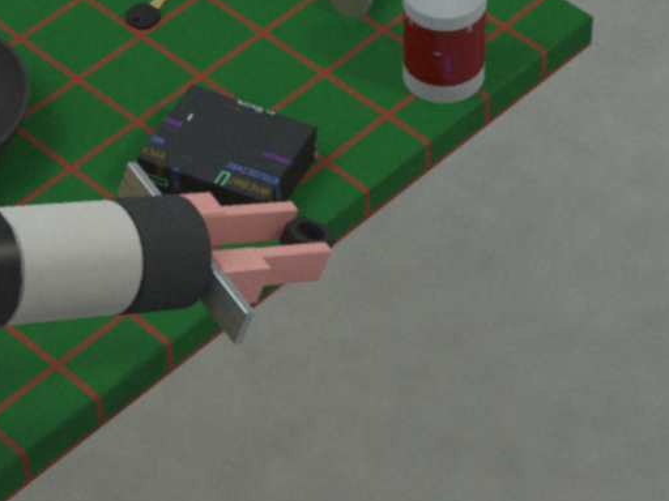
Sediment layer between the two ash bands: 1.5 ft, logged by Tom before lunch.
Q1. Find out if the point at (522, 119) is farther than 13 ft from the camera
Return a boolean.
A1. false

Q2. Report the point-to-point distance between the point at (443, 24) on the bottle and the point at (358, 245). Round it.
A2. 4 ft

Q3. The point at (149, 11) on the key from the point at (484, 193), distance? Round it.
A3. 4 ft

